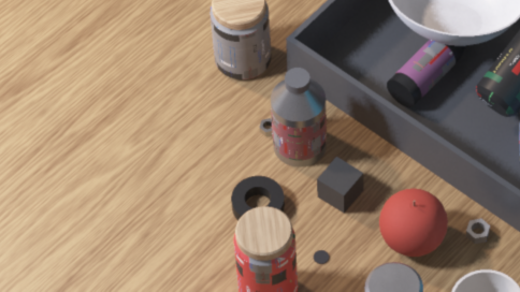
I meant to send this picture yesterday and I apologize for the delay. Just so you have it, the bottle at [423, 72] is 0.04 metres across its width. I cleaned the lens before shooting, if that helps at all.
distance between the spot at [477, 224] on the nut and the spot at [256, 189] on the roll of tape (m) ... 0.25
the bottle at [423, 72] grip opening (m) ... 0.04
